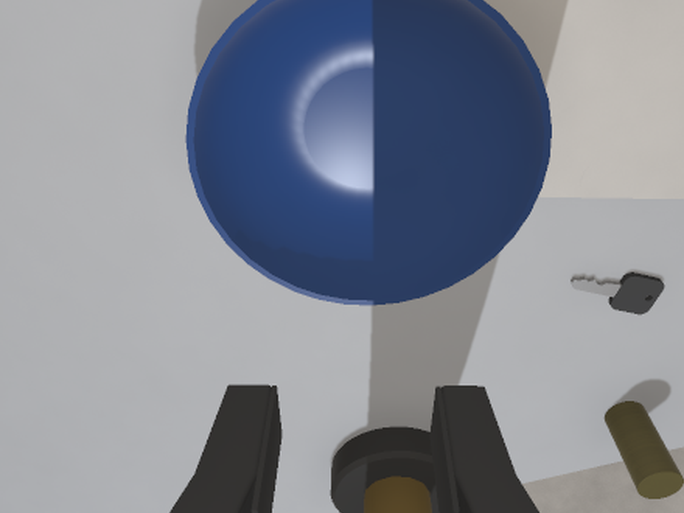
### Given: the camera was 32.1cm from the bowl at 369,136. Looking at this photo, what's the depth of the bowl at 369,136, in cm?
32.1cm

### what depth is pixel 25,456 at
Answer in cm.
49.5cm

